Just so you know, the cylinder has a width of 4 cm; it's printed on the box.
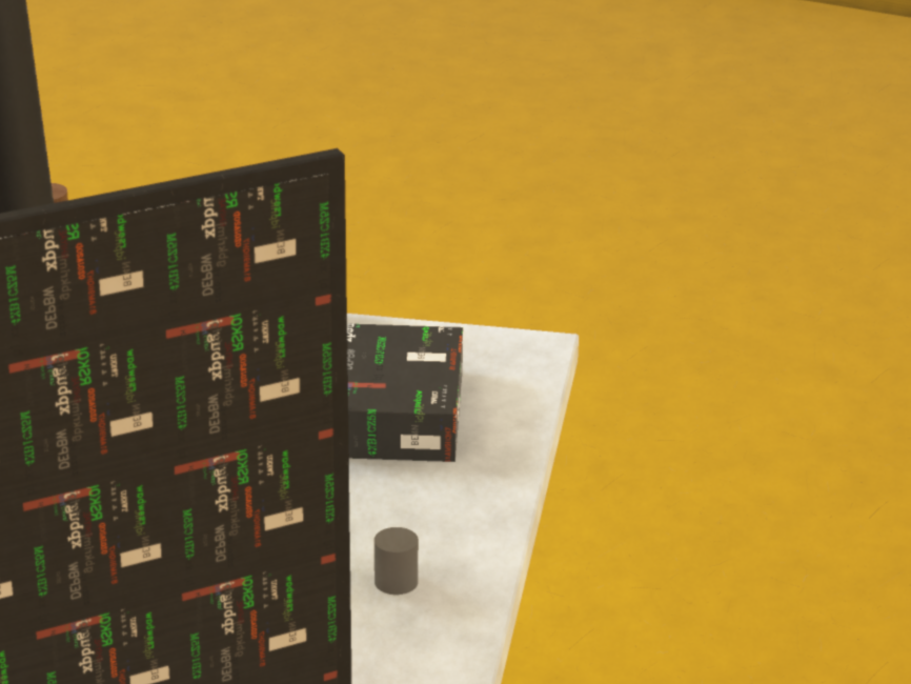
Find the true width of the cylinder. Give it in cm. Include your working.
True span ≈ 4.0 cm (given)
There's nothing to calculate: the width is 4.0 cm.
